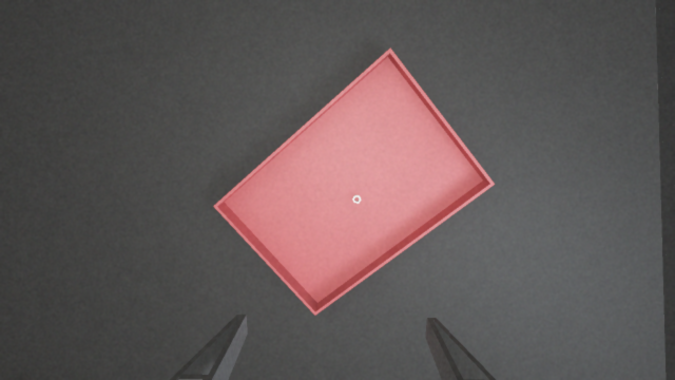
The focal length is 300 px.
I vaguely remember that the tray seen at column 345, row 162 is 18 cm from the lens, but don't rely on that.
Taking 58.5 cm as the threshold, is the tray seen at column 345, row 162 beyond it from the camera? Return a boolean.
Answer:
False
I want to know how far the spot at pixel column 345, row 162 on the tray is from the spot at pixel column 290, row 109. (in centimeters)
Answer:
9.7
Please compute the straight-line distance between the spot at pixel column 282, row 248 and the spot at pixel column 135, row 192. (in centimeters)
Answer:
22
